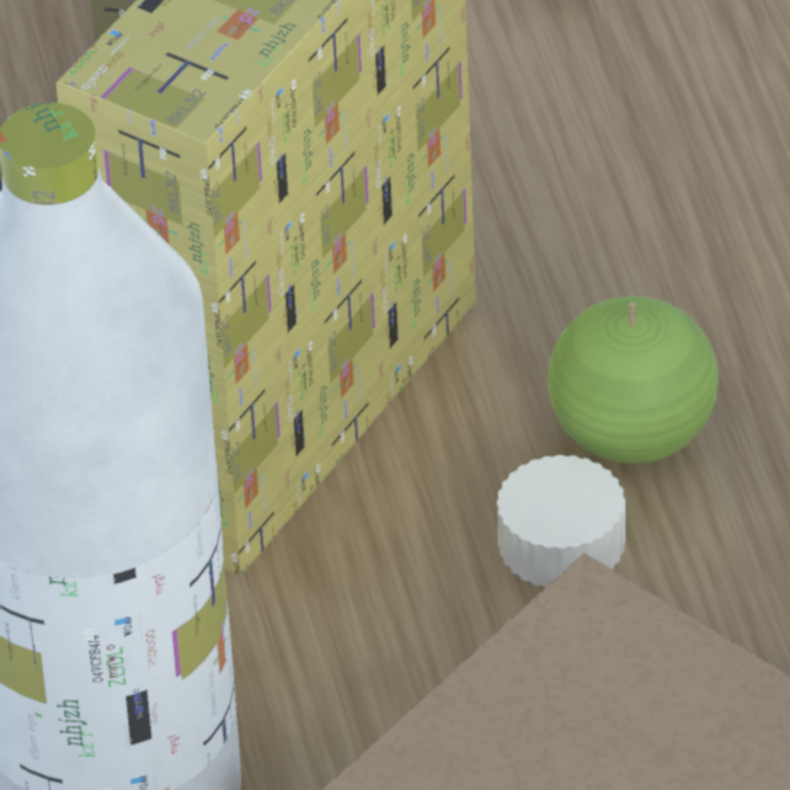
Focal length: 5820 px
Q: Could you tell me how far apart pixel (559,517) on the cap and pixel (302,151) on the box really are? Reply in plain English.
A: They're about 0.17 m apart.
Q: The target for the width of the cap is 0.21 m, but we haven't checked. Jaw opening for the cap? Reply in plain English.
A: Close to 0.05 m.
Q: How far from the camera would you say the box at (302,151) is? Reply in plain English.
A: About 2.02 m from the camera.
